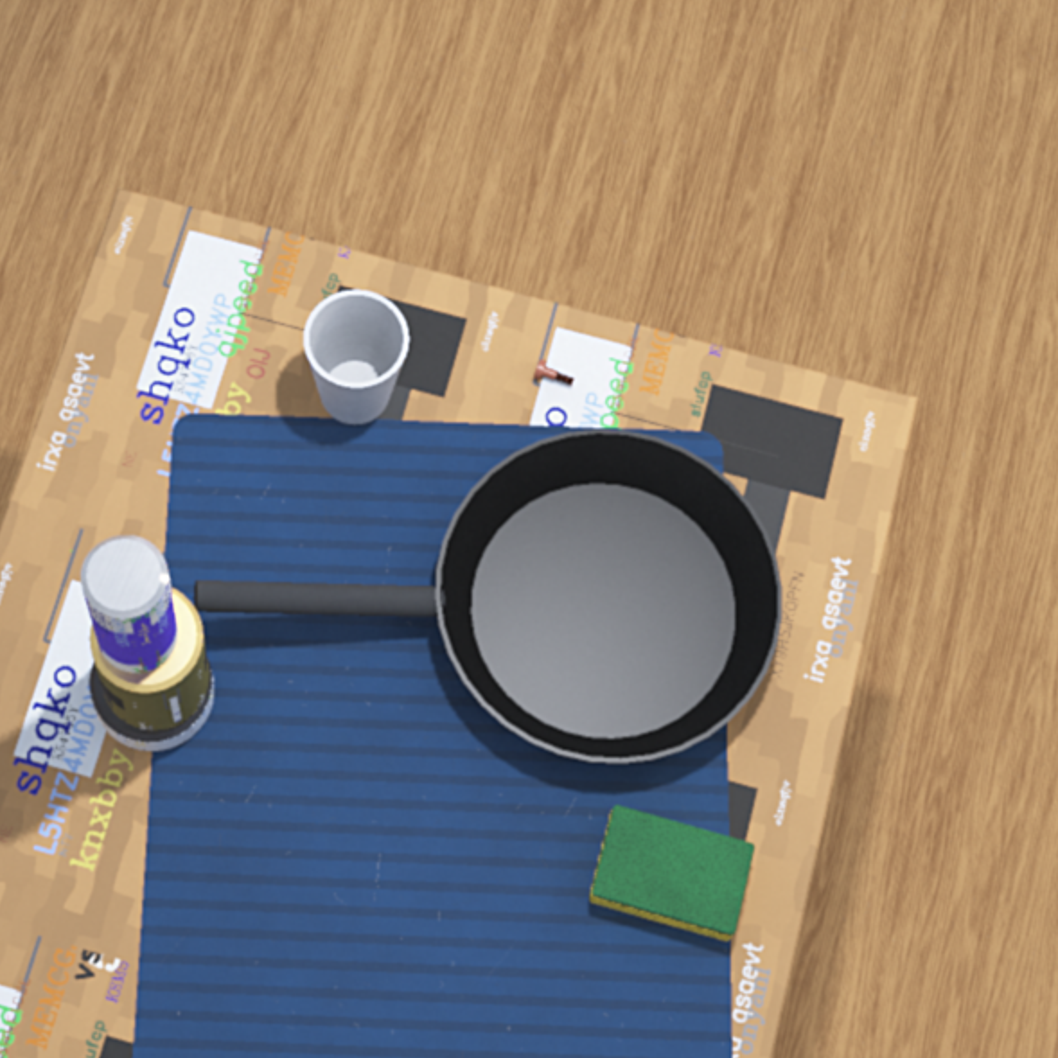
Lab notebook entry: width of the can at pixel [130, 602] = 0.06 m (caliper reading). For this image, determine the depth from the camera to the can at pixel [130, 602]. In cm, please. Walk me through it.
Real size = 6.0 cm (as stated)
Opposite edges: (91, 615), (170, 592)
Size in the image = √((170 - 91)² + (615 - 592)²) = 82 px
Focal length ≈ 2720 px
Distance from the camera = focal length · real size / size in the image = 2720 · 6.0 / 82 = 199.0 cm
